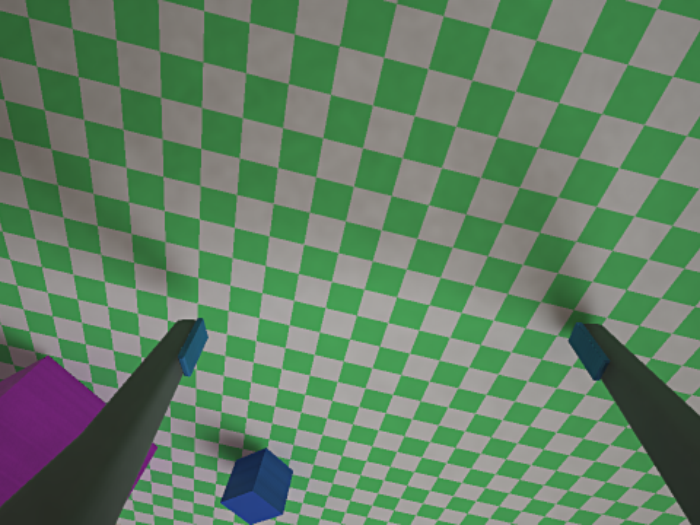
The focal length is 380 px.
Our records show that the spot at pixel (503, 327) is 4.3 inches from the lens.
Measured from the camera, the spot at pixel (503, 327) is 4.3 inches away.
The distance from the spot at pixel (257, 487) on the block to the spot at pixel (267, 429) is 0.8 inches.
